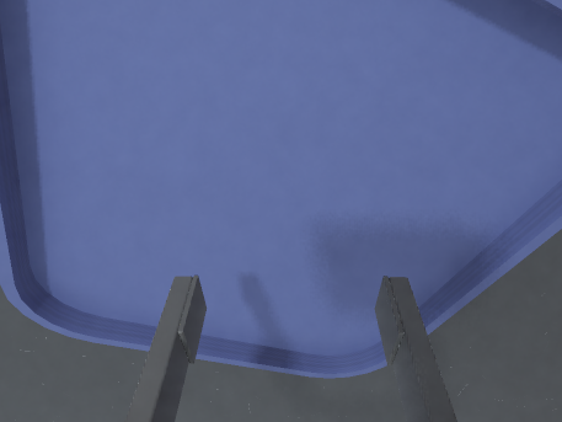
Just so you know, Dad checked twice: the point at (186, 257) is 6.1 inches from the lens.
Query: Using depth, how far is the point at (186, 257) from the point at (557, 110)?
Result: Around 6 inches
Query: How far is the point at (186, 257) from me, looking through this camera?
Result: 6.1 inches
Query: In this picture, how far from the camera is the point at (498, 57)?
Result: Around 3.9 inches
